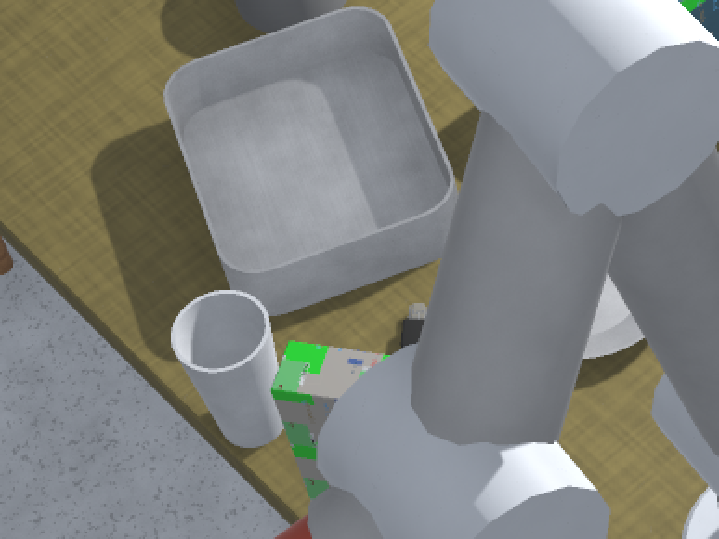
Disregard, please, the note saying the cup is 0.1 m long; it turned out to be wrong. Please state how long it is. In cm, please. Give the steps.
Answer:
Distance from the camera ≈ 197.0 cm
Edges: (200, 298), (279, 430)
Span in pixels = √((279 − 200)² + (430 − 298)²) = 154 px
Focal length ≈ 2830 px
True span = distance from the camera × span in pixels ÷ focal length = 197.0 × 154 ÷ 2830 = 10.7 cm
